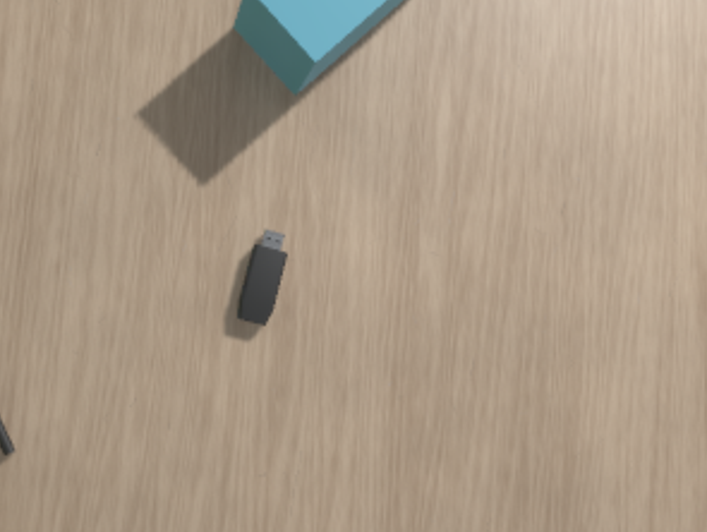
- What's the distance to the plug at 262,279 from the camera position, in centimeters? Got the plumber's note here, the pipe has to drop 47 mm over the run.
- 36.3 centimetres
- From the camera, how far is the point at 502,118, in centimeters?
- 40.1 centimetres
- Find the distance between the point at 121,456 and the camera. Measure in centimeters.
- 35 centimetres
